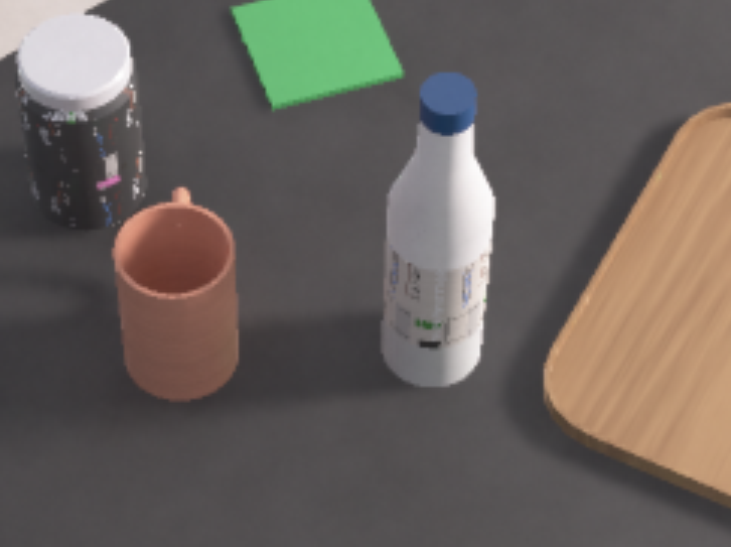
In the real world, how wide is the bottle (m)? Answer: roughly 0.06 m
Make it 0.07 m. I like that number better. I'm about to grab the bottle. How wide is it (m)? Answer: roughly 0.06 m
